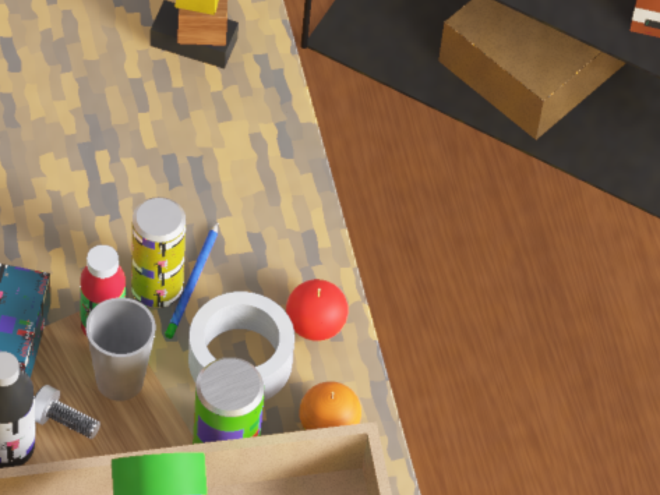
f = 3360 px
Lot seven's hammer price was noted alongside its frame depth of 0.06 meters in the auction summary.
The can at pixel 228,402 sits 3.23 meters from the camera.
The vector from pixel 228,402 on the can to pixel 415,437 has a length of 1.06 meters.
